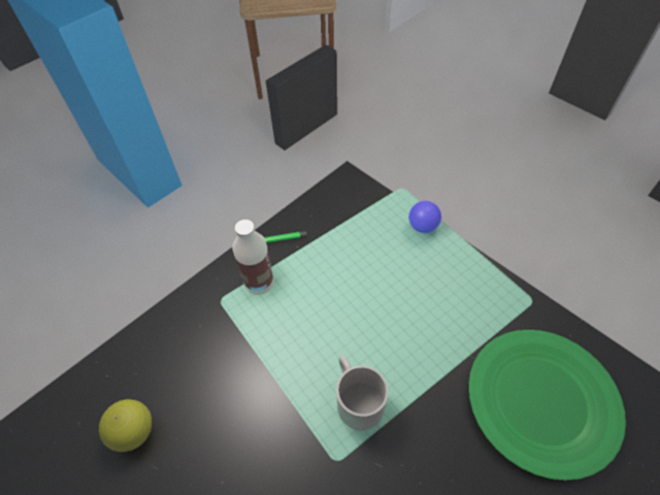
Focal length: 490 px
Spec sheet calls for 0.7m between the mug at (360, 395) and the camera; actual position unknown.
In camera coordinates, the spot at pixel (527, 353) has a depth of 0.85m.
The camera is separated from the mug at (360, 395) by 0.82m.
